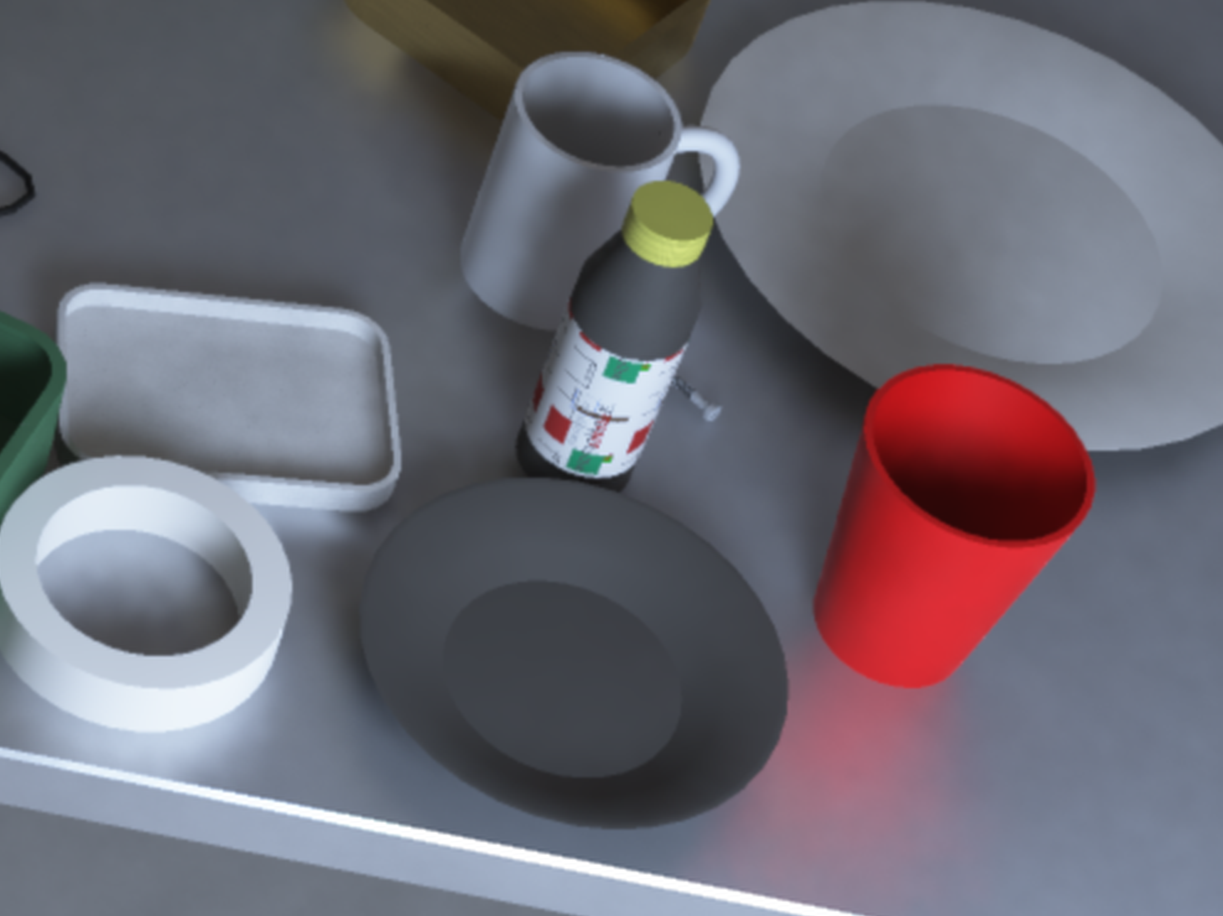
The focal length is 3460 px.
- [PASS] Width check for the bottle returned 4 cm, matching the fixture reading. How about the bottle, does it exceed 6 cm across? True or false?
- False
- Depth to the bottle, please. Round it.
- Around 111 cm
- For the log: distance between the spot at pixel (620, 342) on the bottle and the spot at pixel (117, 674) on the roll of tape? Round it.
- Around 20 cm
